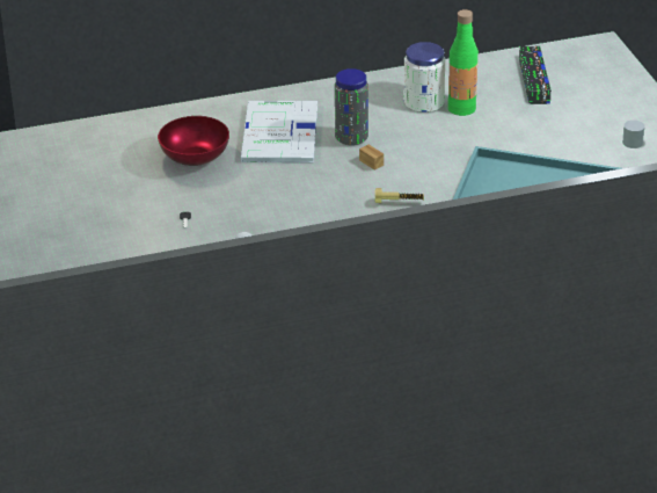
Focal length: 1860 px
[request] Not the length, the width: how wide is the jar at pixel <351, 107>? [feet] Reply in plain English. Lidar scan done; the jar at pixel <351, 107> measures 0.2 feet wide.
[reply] Measured across, the jar at pixel <351, 107> comes to 0.2 feet.
